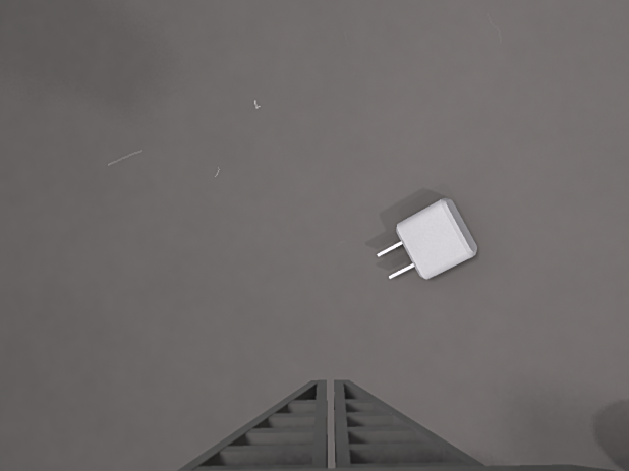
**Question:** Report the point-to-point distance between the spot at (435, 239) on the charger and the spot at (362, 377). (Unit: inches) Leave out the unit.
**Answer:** 3.8

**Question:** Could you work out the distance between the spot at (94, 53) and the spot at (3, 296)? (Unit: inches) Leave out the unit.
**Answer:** 8

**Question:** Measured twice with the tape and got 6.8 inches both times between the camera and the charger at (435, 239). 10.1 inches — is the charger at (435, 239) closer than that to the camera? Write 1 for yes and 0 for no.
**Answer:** 1

